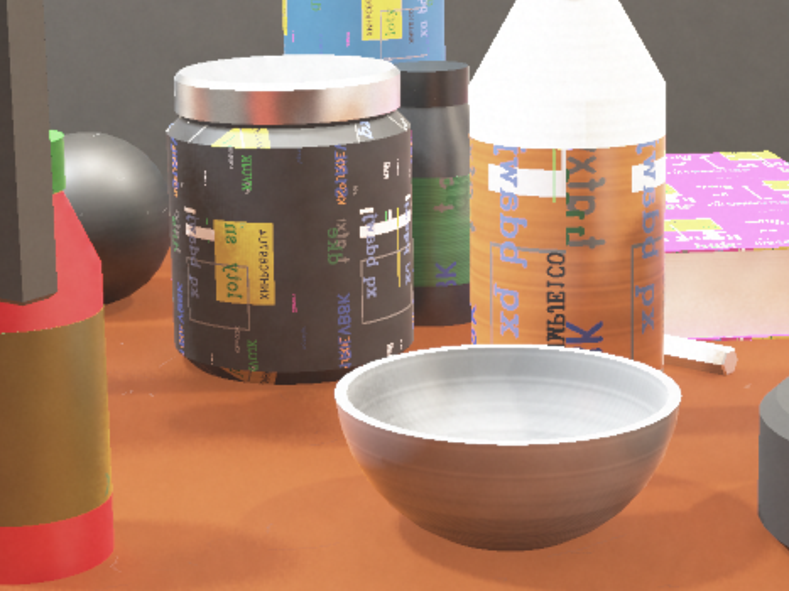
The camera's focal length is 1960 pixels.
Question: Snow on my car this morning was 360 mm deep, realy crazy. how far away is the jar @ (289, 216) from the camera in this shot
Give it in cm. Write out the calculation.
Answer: Physical span ≈ 11.4 cm
Edges: (285, 57), (297, 384)
Span in pixels = sqrt((297 - 285)^2 + (384 - 57)^2) = 327 px
Depth = focal length * physical span / span in pixels = 1960 * 11.4 / 327 = 68.3 cm
